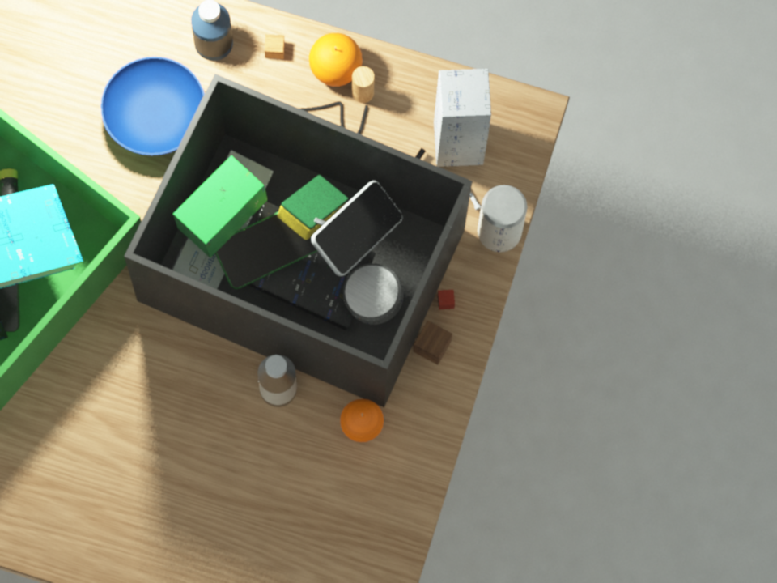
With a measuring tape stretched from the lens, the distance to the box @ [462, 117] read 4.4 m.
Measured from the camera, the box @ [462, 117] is 4.4 m away.
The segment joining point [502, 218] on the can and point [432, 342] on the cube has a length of 0.3 m.
